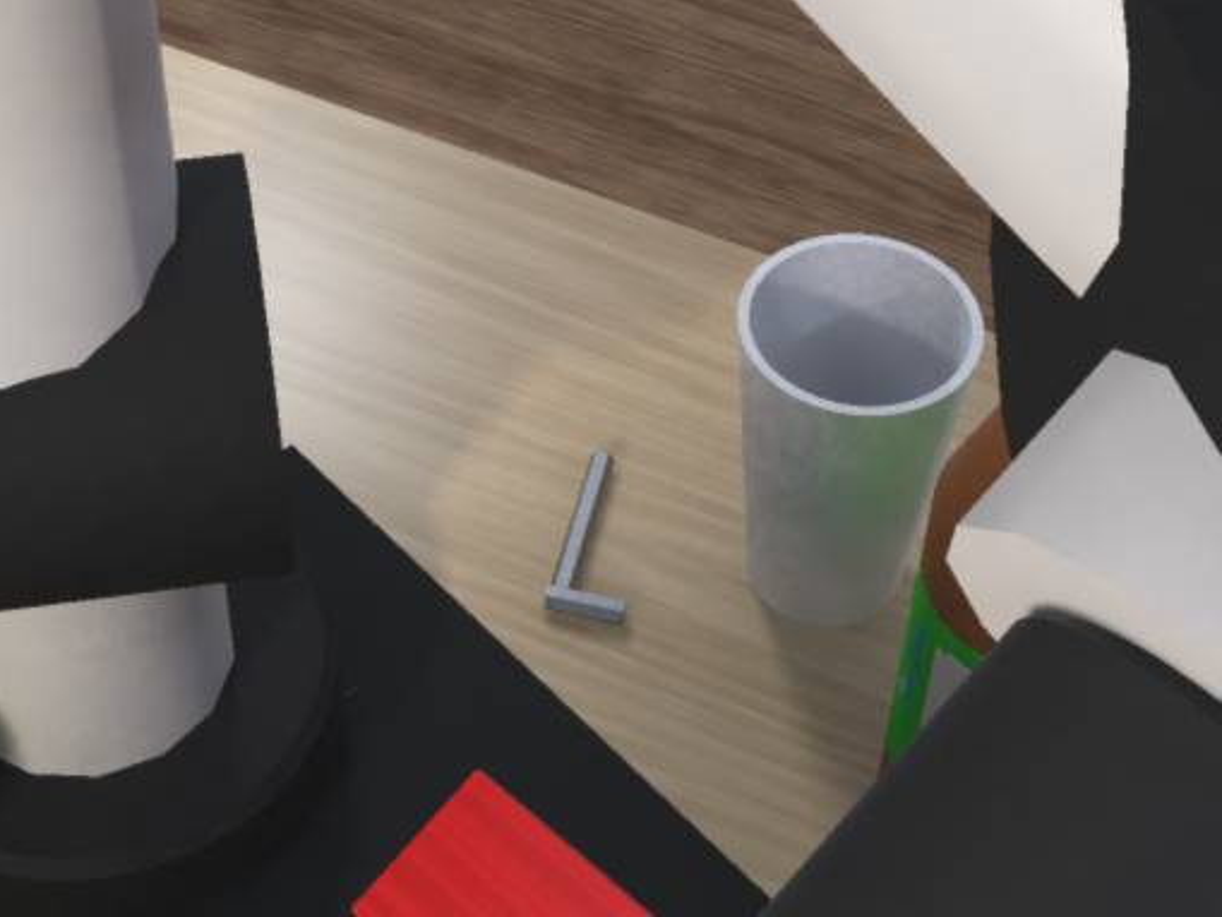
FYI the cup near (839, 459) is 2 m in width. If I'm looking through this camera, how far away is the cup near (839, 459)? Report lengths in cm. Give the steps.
2 m can't be right, so I'll go by the picture.
Actual size ≈ 5.6 cm
Opposite edges: (743, 430), (951, 430)
Apparent size = 951 − 743 = 208 px
Focal length ≈ 2660 px
Distance from the camera = focal length × actual size / apparent size = 2660 × 5.6 / 208 = 71.6 cm
